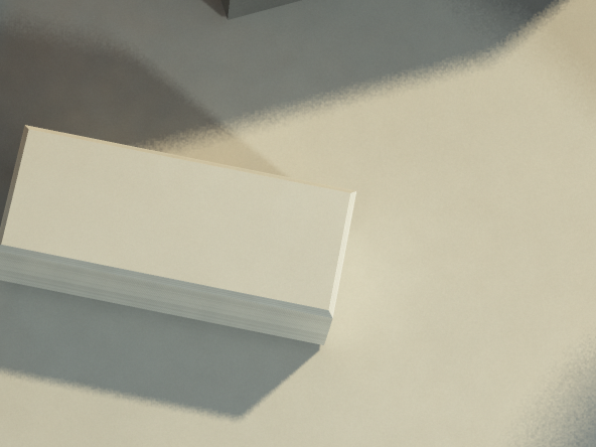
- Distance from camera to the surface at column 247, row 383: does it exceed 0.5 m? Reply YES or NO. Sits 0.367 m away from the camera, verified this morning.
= NO.
